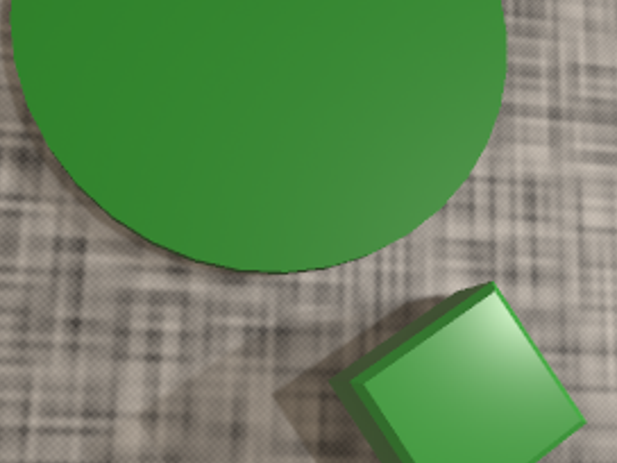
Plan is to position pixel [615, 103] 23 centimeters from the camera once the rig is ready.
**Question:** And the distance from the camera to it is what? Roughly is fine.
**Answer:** approximately 16 centimeters

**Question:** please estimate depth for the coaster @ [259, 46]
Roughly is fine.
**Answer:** approximately 15 centimeters

